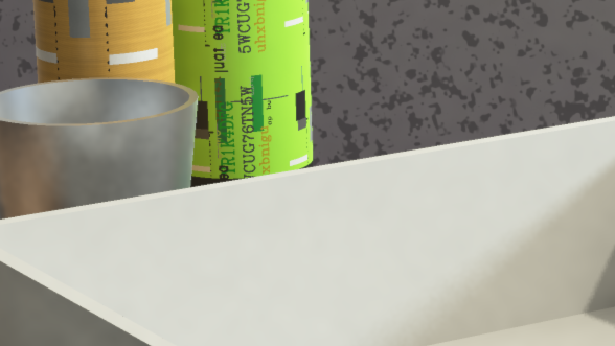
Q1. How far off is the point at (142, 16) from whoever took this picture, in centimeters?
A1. about 102.2 cm

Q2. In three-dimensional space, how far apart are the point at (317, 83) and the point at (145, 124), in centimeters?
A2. about 62.3 cm

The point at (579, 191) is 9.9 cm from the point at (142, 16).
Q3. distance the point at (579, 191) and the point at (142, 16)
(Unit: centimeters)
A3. 9.9 cm

